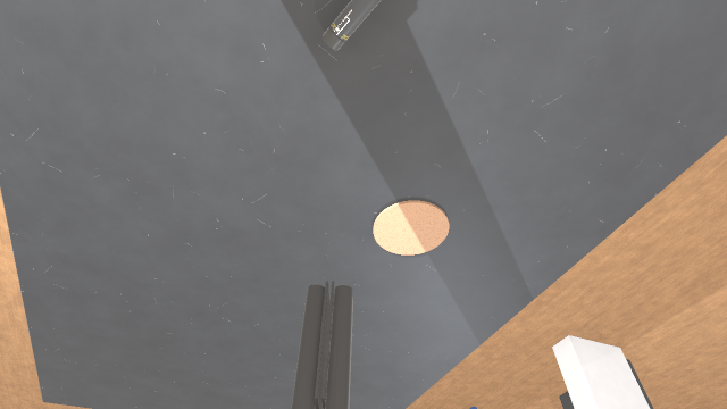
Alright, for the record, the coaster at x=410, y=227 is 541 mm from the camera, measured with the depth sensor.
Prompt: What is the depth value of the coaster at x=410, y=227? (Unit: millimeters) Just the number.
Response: 541

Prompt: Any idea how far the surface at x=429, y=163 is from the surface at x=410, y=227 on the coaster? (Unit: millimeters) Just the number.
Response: 100

